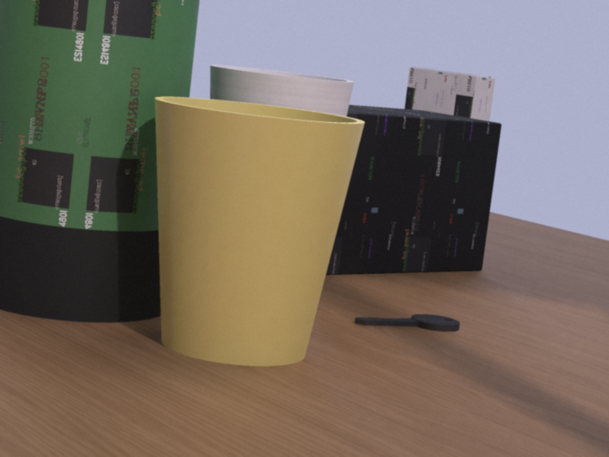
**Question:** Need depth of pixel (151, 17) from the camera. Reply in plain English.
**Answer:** Its depth is about 592 mm.

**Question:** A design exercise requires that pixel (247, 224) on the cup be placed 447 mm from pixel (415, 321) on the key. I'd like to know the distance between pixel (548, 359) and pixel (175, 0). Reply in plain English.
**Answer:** 230 mm

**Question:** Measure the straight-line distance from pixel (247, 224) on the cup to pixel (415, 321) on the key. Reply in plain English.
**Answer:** Looks like 159 mm.

